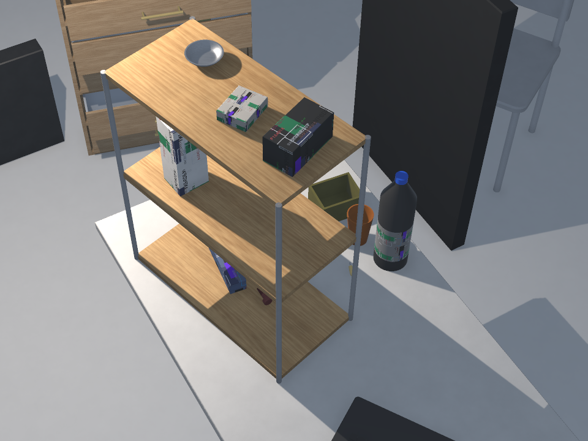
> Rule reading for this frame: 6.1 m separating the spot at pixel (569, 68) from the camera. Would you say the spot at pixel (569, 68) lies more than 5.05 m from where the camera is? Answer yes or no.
Yes.
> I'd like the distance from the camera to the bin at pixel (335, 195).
3.71 m.
